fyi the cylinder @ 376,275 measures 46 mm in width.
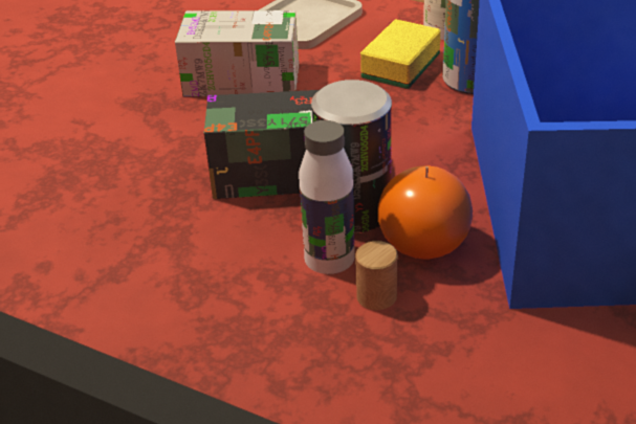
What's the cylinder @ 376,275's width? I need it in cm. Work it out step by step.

Actual span = 4.6 cm, as given
No estimate is needed, so the answer is 4.6 cm.
